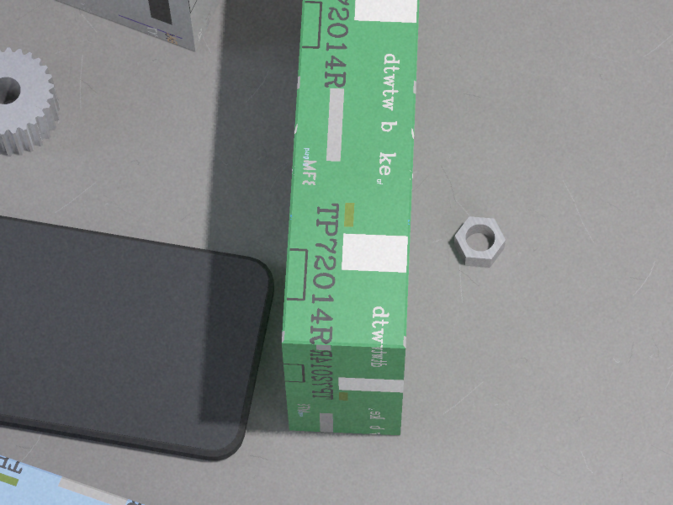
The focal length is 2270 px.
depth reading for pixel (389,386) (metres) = 0.76
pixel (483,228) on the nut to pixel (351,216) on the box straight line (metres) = 0.1
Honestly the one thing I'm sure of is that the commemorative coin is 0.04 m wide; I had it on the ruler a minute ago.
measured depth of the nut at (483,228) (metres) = 0.83
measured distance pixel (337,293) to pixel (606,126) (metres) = 0.17
